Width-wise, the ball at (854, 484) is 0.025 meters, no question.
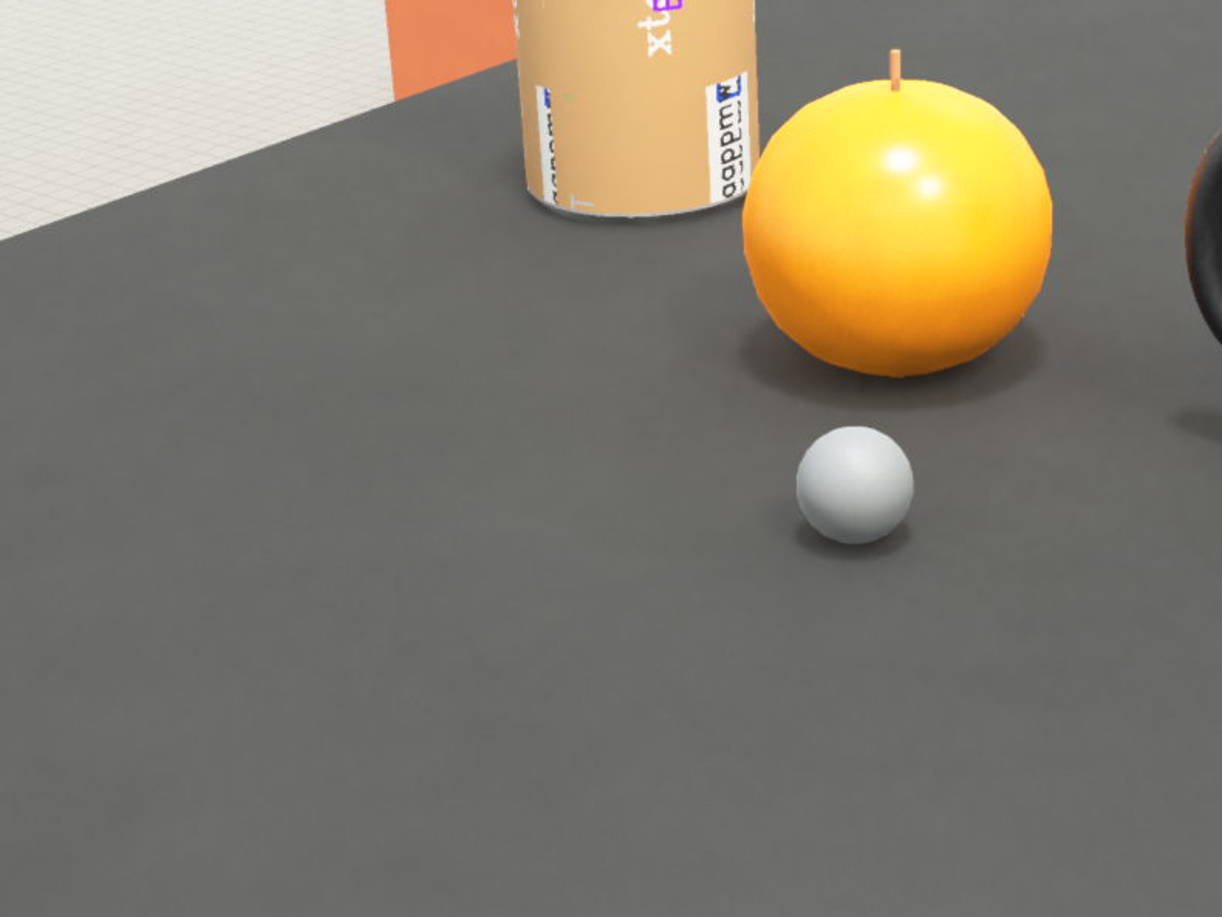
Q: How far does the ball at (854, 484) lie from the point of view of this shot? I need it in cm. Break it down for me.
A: Actual size ≈ 2.5 cm (from the question)
Opposite edges: (797, 485), (911, 485)
Size in the image = 911 - 797 = 114 px
Focal length ≈ 2540 px
Distance = focal length × actual size / size in the image = 2540 × 2.5 / 114 = 55.7 cm
